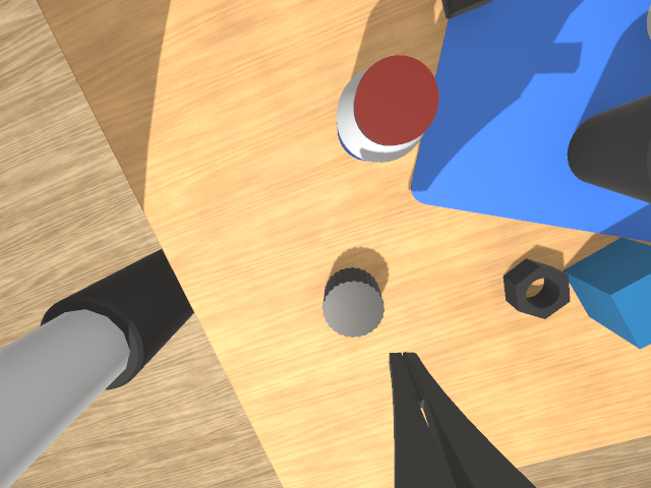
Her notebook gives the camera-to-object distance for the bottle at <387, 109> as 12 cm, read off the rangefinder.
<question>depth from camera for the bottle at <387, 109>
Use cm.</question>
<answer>12 cm, going by the figure you gave.</answer>
